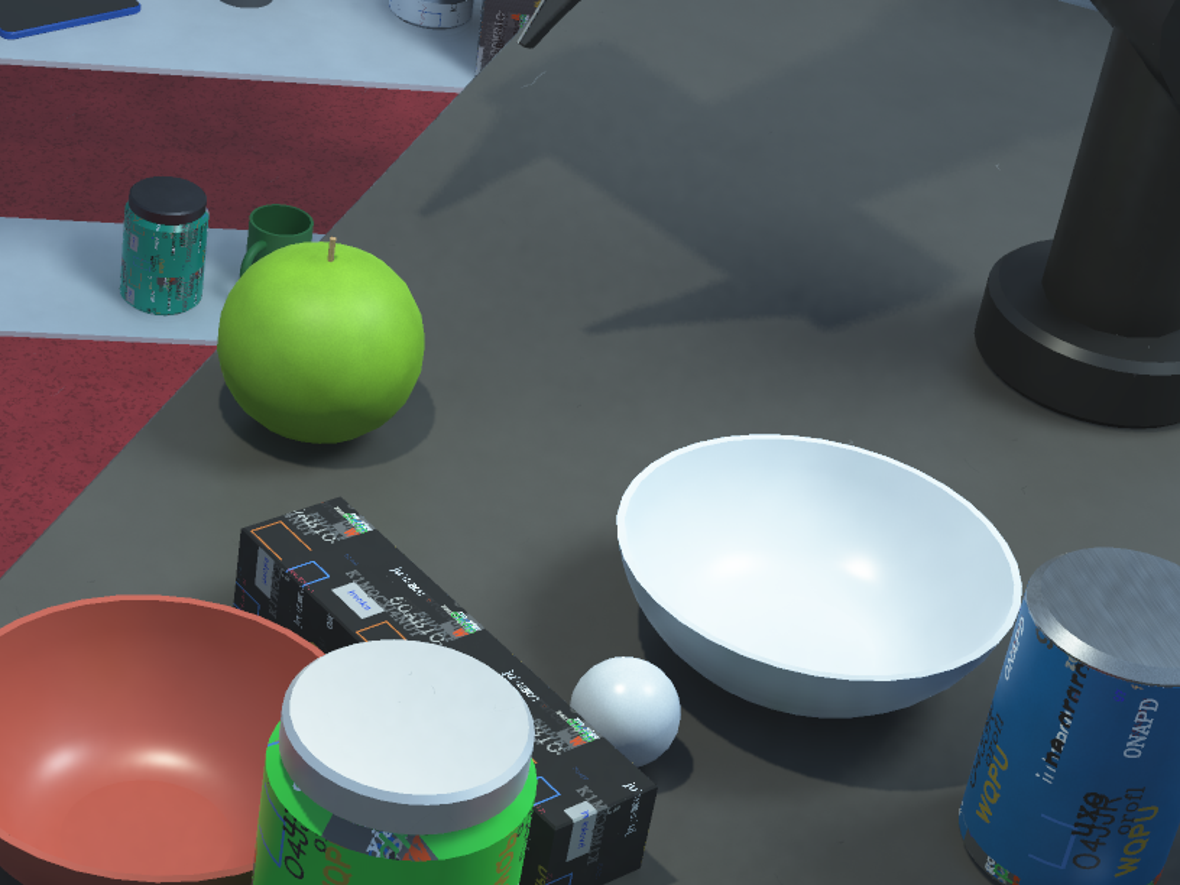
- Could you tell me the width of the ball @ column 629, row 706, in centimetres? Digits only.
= 3.7
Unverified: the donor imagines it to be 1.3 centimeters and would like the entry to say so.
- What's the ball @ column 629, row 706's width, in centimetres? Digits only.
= 3.7
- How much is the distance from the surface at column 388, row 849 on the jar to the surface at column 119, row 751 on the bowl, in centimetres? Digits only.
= 21.3
